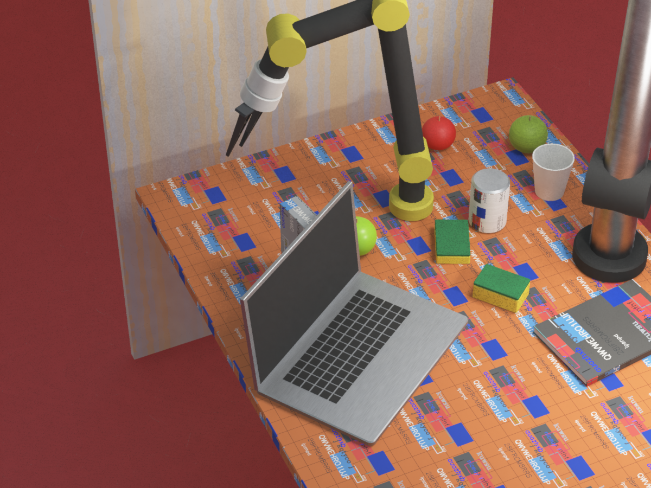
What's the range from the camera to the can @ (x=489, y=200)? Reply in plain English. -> I'd say 10.6 ft.
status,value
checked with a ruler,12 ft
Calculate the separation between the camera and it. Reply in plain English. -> The camera is 12 ft from the can @ (x=489, y=200).
